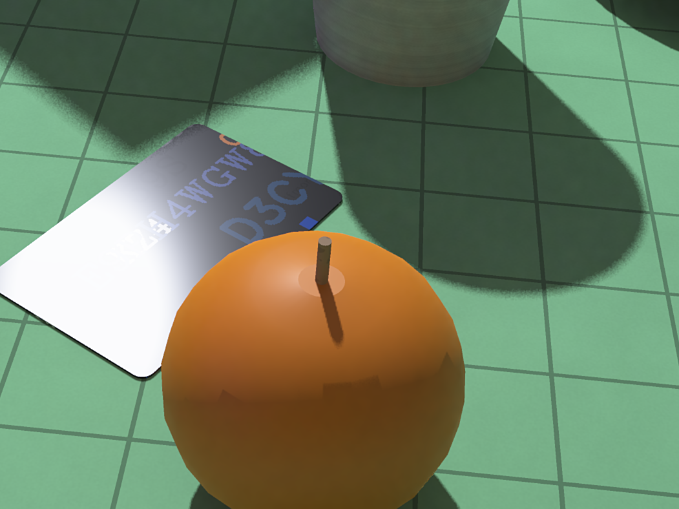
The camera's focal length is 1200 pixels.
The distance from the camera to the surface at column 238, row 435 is 8.7 inches.
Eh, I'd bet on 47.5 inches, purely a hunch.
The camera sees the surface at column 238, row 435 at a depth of 8.7 inches.
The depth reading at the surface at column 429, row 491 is 10.5 inches.
